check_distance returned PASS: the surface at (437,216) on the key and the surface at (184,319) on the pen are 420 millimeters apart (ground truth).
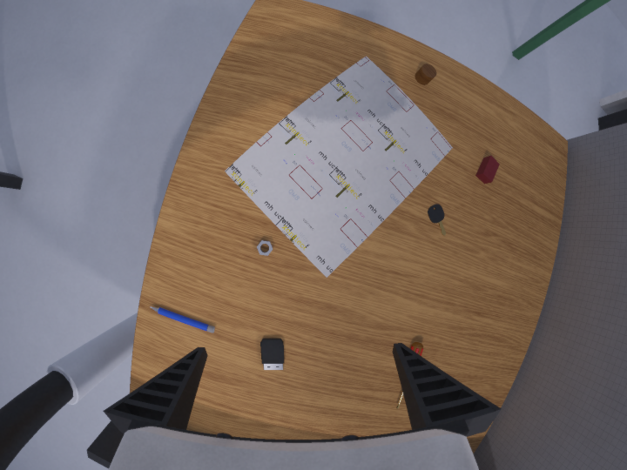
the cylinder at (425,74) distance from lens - 387 millimeters
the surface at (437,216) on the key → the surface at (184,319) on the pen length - 420 millimeters
